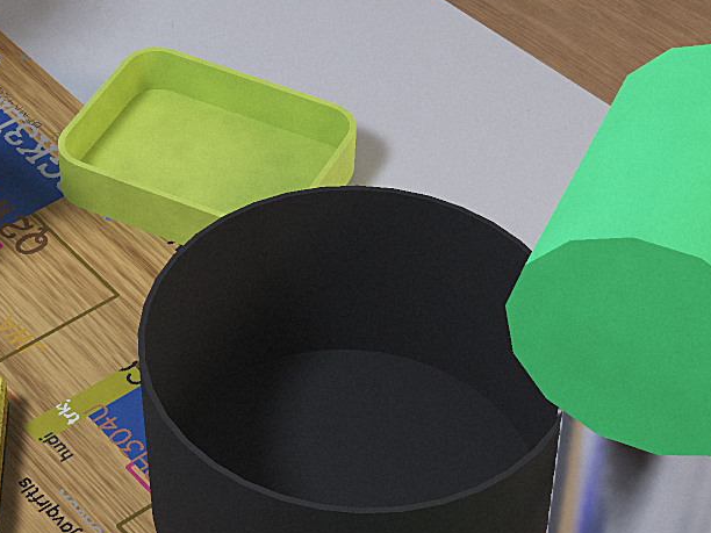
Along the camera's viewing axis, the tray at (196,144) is 1195 mm out.
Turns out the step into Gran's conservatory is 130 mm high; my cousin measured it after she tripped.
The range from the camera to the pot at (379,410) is 1058 mm.
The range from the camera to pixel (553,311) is 623 mm.
